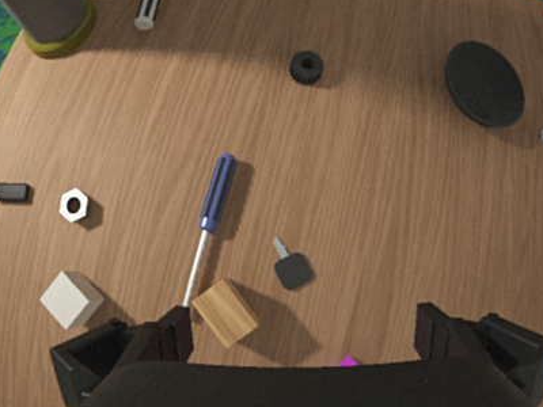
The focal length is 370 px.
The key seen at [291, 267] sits 12 inches from the camera.
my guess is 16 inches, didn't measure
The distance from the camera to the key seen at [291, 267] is 12 inches.
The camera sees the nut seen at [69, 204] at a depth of 12 inches.
